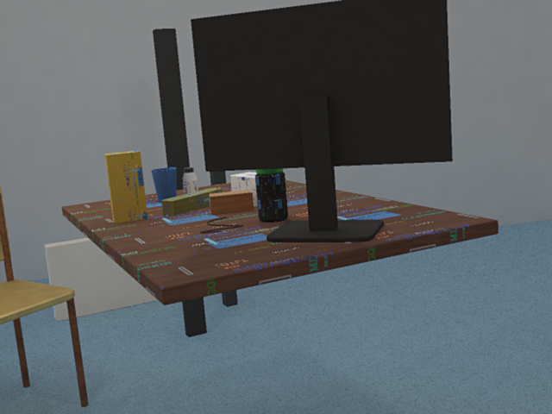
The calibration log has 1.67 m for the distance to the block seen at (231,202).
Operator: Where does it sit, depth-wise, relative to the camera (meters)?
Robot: 1.67
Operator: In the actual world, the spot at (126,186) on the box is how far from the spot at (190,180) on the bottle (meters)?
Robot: 0.31
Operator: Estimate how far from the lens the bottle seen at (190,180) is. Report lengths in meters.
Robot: 1.94
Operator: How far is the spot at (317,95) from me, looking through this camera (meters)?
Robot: 1.3
